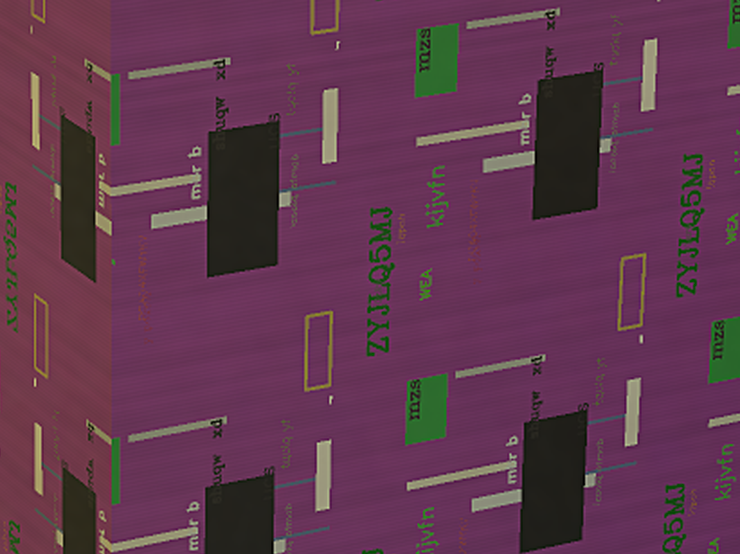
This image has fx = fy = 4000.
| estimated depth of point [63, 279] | 0.605 m. |
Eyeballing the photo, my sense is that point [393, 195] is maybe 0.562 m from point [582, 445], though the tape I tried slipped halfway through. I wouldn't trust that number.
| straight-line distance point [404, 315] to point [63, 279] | 0.054 m. |
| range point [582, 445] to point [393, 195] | 0.061 m. |
